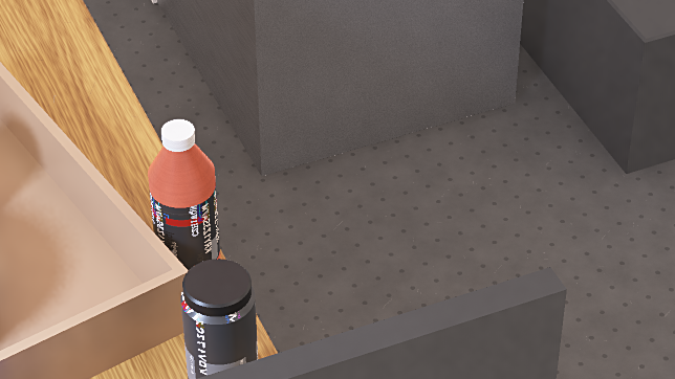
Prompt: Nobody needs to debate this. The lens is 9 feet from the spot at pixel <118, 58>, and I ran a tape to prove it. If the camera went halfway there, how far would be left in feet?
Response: 4.5 feet.

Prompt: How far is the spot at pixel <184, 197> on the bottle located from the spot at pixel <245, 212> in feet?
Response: 3.4 feet.

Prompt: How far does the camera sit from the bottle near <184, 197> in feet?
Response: 4.8 feet.

